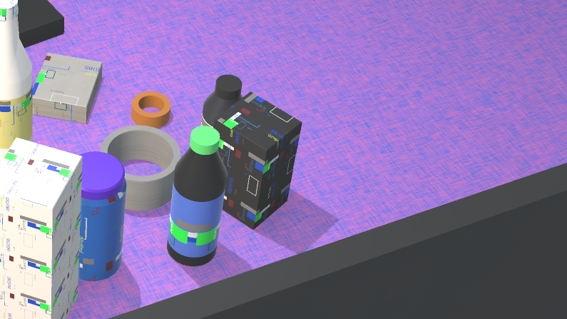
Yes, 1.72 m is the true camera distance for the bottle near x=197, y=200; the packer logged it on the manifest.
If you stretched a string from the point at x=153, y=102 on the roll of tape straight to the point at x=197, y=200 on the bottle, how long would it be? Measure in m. Measured point to point, the point at x=153, y=102 on the roll of tape and the point at x=197, y=200 on the bottle are 0.36 m apart.
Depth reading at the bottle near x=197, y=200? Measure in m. Along the camera's viewing axis, the bottle near x=197, y=200 is 1.72 m out.
